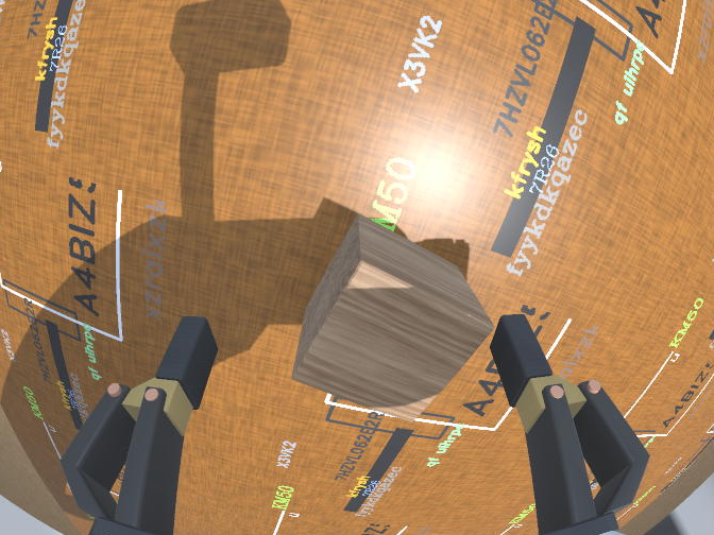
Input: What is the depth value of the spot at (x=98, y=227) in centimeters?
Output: I'd say 16.6 cm.
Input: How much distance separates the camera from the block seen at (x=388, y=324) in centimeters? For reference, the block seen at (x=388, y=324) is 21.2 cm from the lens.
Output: 21.2 cm from the camera.
